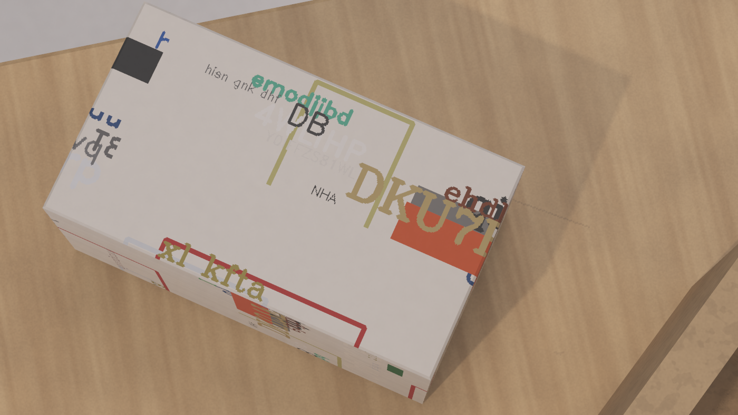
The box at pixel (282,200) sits 57cm from the camera.
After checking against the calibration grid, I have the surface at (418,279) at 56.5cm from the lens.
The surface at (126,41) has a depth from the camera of 57.9cm.
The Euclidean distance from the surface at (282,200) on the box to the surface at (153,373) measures 9.4cm.
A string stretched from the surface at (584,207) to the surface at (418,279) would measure 9.8cm.
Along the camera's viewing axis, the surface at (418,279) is 56.5cm out.
